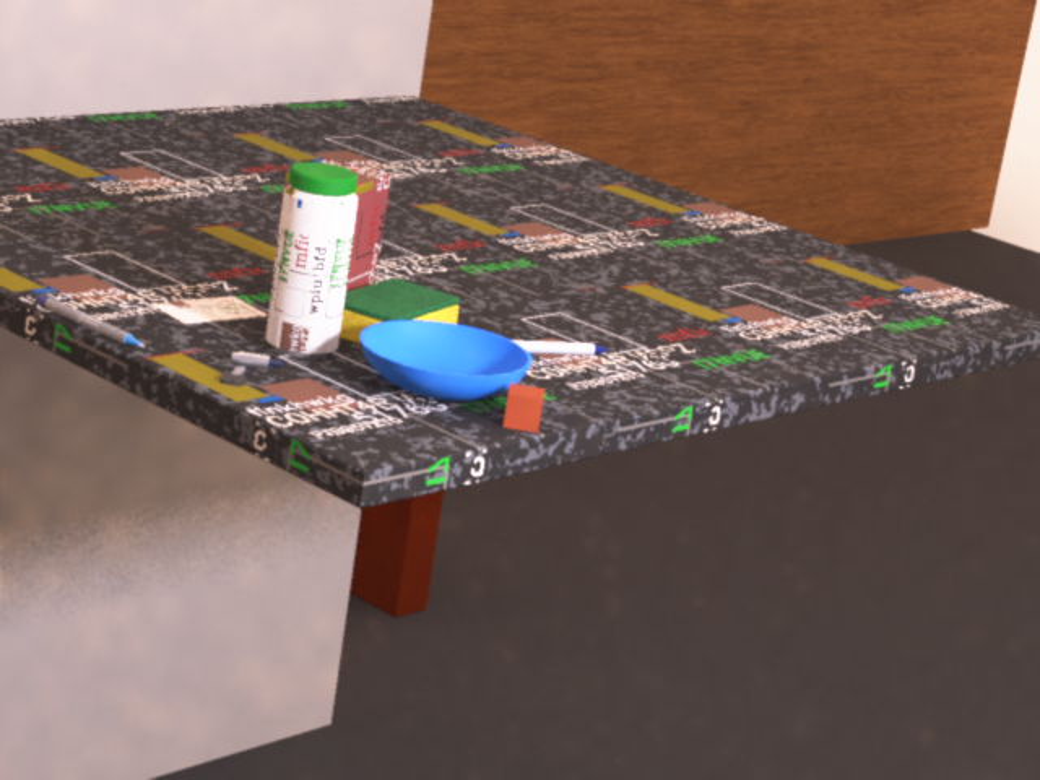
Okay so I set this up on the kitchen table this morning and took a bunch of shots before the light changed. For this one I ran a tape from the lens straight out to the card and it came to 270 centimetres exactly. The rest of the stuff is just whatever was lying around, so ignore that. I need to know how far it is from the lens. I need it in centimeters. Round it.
270 centimetres.
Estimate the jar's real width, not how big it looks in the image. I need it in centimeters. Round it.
7 centimetres.
